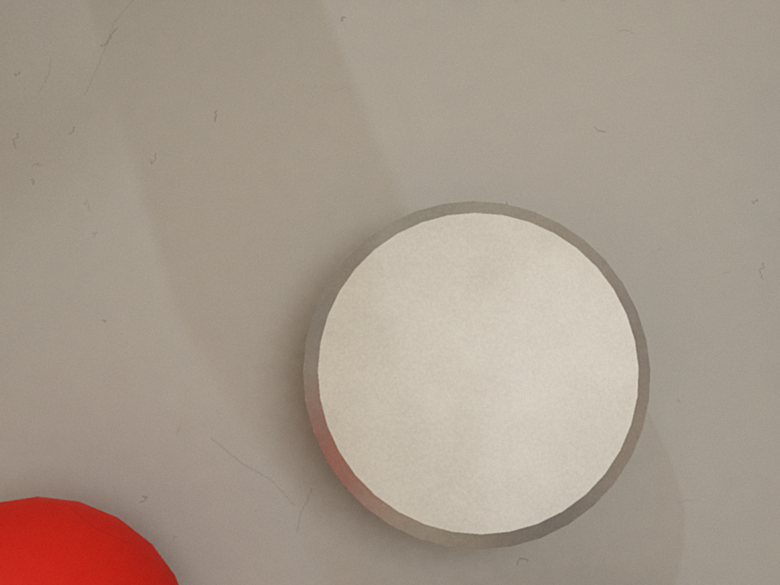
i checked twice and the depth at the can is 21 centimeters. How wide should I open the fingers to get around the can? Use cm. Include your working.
Depth ≈ 21.0 cm (from the question)
Endpoints: (303, 375), (649, 375)
Size in the image = 649 − 303 = 346 px
Focal length ≈ 880 px
Physical size = depth × size in the image ÷ focal length = 21.0 × 346 ÷ 880 = 8.3 cm
